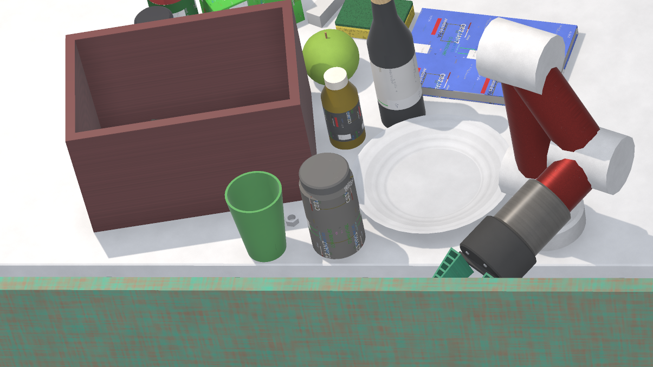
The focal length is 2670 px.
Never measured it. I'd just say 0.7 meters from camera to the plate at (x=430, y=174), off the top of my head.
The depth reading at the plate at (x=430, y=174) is 3.5 meters.
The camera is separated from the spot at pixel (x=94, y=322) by 3.1 meters.
